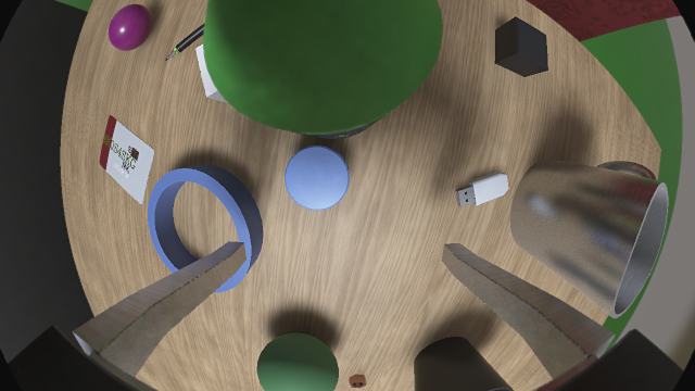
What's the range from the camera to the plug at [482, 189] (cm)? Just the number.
14.6
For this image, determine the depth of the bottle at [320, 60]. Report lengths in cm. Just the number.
3.4
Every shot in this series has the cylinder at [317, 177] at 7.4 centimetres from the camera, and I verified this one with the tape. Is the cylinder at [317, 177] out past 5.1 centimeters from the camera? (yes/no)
Yes.
